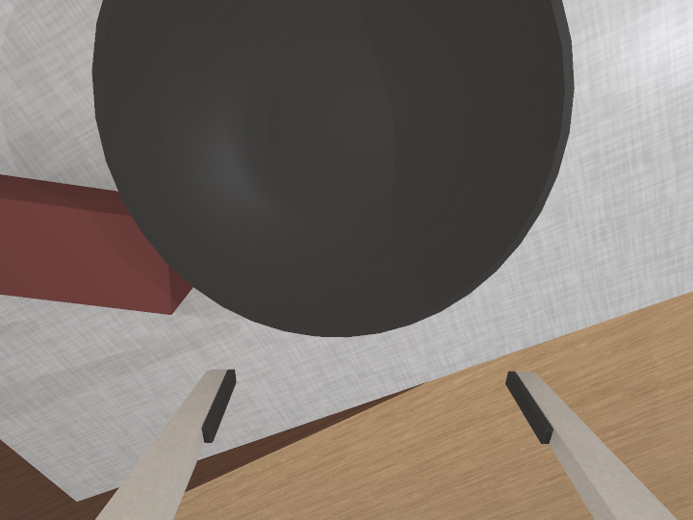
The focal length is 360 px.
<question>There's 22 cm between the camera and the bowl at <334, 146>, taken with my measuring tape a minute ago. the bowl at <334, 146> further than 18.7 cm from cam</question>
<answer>Yep</answer>
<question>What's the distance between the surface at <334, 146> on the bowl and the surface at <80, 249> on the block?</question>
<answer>About 16.1 cm</answer>
